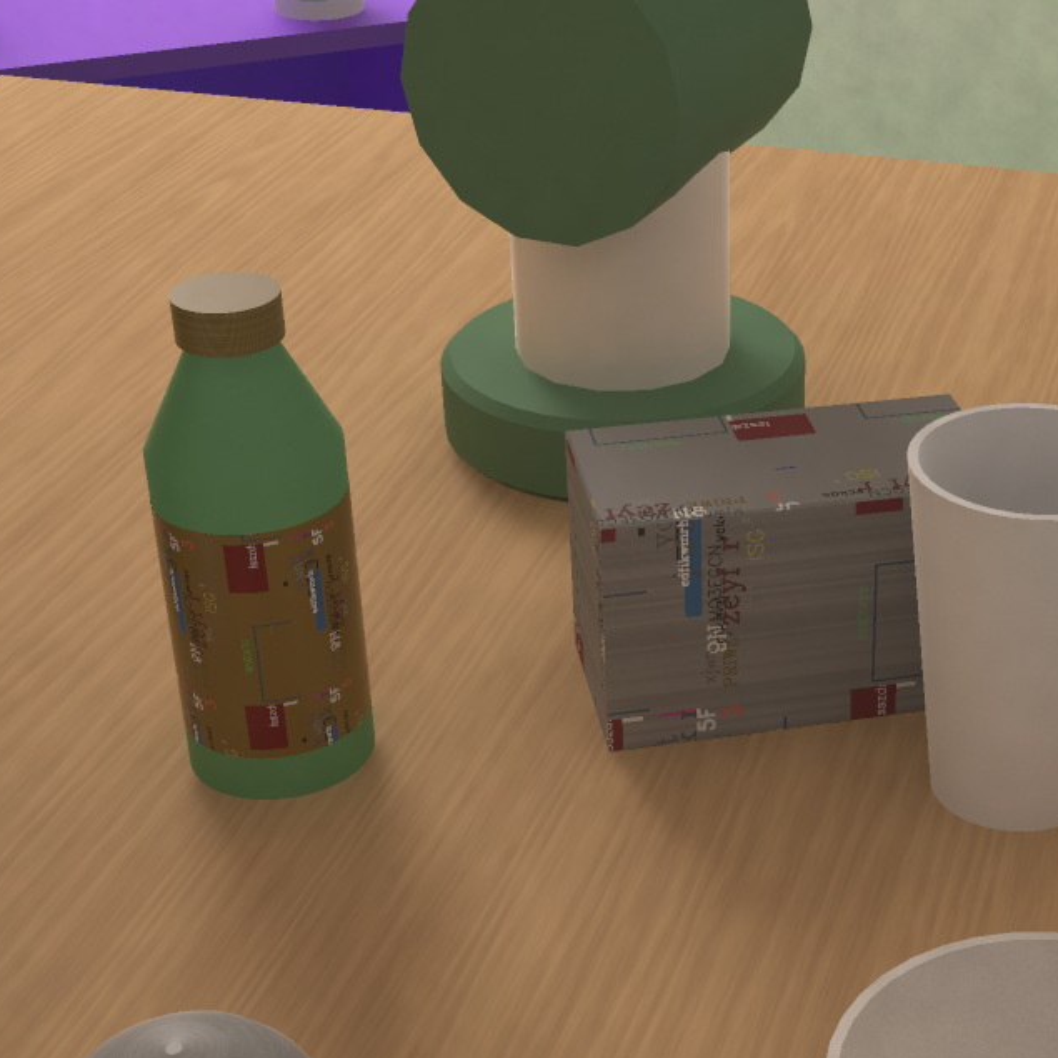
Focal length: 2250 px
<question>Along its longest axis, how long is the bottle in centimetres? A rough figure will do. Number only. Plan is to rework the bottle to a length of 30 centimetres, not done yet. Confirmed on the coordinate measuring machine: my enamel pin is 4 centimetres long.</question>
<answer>16</answer>
